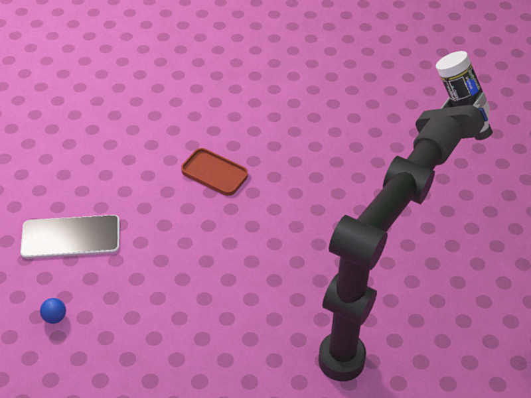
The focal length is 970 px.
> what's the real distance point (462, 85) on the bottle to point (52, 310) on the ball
0.71m
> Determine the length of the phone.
0.16m
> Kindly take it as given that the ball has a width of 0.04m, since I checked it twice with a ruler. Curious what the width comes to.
0.04m
